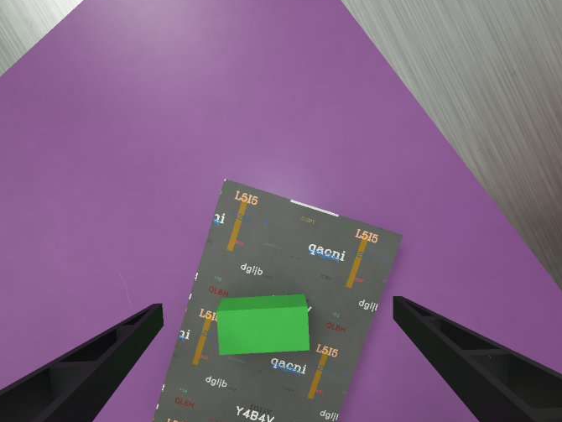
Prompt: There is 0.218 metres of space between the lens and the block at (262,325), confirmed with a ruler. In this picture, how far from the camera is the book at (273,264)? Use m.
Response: Roughly 0.241 metres

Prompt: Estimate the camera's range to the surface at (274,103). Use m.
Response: Roughly 0.247 metres

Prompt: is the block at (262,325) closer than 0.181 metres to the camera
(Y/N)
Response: N

